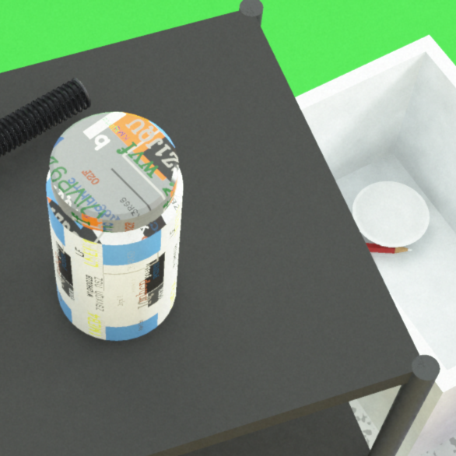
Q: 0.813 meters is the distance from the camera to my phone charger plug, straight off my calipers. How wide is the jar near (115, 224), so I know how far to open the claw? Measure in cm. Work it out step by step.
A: Distance from the camera ≈ 60.1 cm
Edges: (50, 226), (180, 226)
Size in pixels = 180 - 50 = 130 px
Focal length ≈ 1250 px
Actual size = distance from the camera × size in pixels / focal length = 60.1 × 130 / 1250 = 6.3 cm
